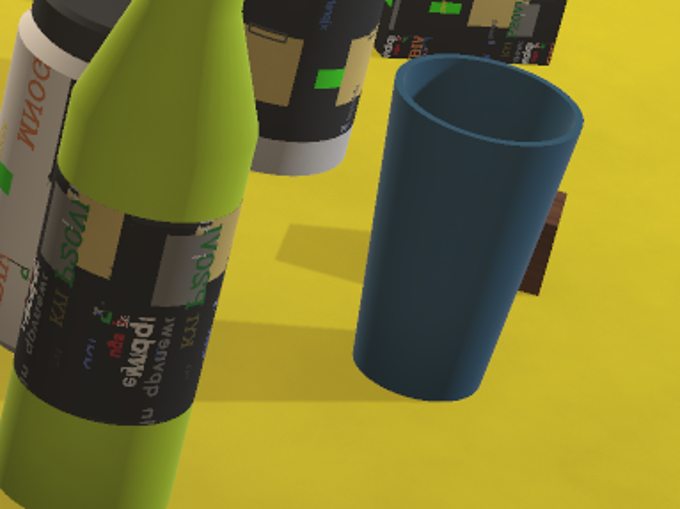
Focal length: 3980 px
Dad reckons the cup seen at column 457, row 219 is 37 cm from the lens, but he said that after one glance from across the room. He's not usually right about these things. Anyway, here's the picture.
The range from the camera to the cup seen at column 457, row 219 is 138 cm.
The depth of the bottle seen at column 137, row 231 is 124 cm.
